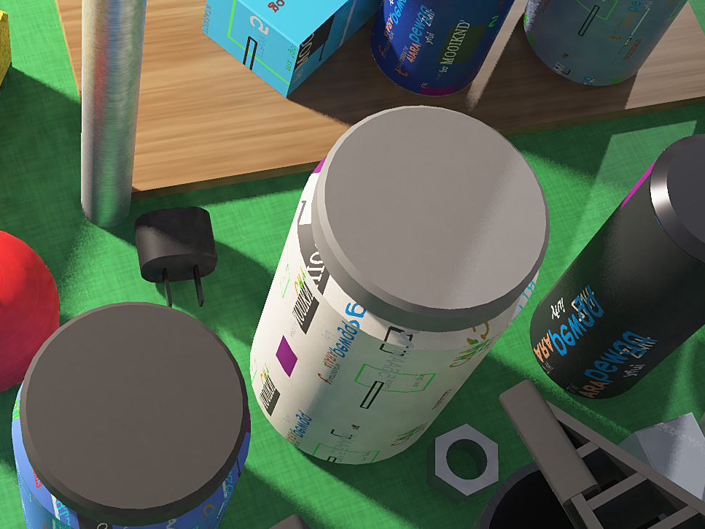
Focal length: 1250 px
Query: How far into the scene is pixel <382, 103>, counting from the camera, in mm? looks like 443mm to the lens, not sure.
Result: 564mm
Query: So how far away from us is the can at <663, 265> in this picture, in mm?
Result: 426mm
